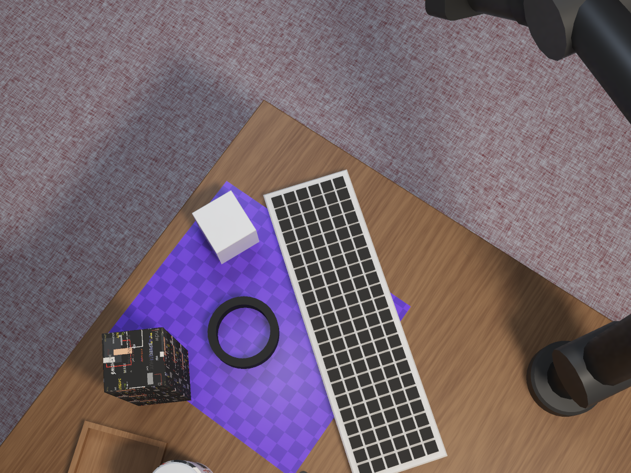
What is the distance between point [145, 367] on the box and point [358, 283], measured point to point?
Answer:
That's roughly 348 mm.
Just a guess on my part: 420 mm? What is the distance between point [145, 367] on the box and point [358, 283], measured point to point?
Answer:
Estimated: 348 mm.
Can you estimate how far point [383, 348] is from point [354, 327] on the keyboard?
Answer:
Straight line: 51 mm.
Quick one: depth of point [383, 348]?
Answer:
About 1213 mm from the camera.
